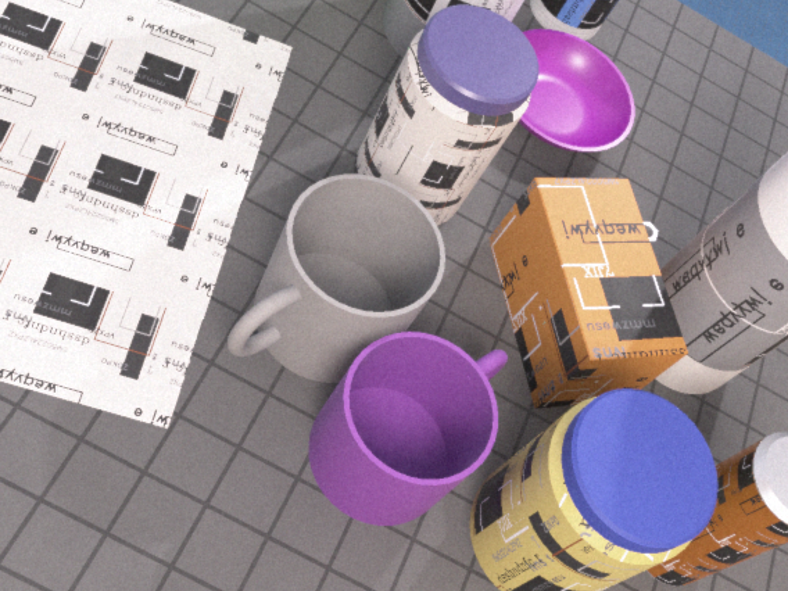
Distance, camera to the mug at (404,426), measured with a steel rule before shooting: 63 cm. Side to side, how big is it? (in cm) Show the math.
Depth = 63.0 cm (given)
Edge pixels: (320, 411), (489, 449)
Size in pixels = √((489 − 320)² + (449 − 411)²) = 173 px
Focal length ≈ 1020 px
Physical size = depth × size in pixels ÷ focal length = 63.0 × 173 ÷ 1020 = 10.7 cm
